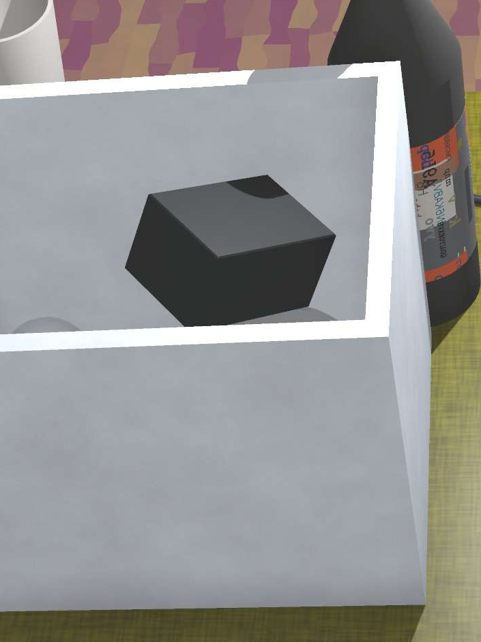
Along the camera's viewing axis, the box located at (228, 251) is 996 mm out.
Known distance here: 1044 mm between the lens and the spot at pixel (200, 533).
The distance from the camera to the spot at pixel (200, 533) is 1044 mm.
